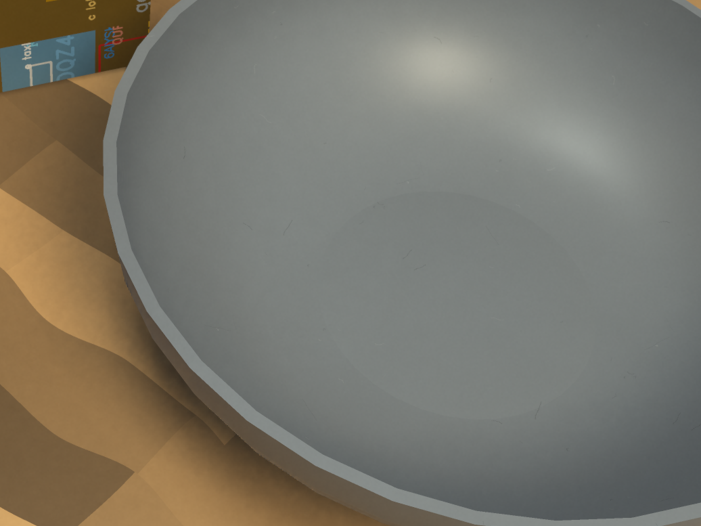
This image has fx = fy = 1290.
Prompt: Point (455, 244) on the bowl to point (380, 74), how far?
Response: 5.6 cm.

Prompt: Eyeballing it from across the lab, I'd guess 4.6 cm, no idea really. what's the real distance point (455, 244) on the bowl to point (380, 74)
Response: 5.6 cm.

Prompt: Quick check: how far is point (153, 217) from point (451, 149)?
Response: 10.2 cm.

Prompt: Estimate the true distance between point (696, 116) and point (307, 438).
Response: 15.1 cm.

